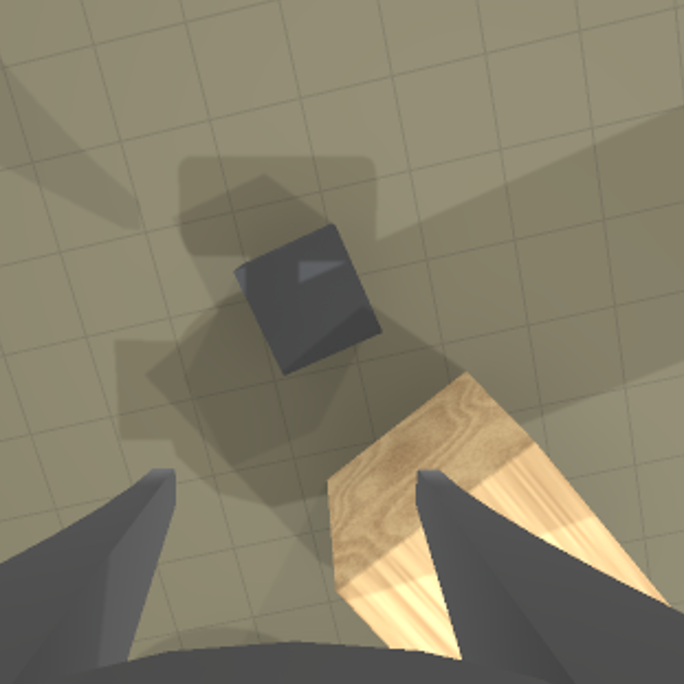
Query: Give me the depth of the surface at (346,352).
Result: The depth of the surface at (346,352) is 0.181 m.
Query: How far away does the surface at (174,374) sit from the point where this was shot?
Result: The z-distance from the camera to the surface at (174,374) is 0.179 m.
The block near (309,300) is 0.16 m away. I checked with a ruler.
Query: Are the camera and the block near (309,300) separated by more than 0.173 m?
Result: No.
